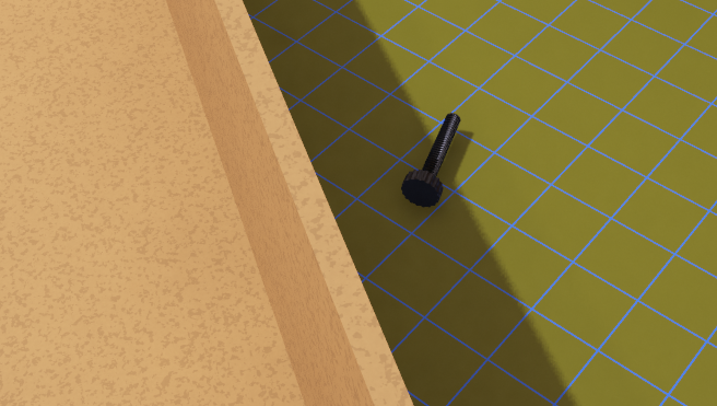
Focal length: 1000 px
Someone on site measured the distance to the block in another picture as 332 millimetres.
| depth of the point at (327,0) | 293 millimetres |
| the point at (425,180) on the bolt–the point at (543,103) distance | 49 millimetres |
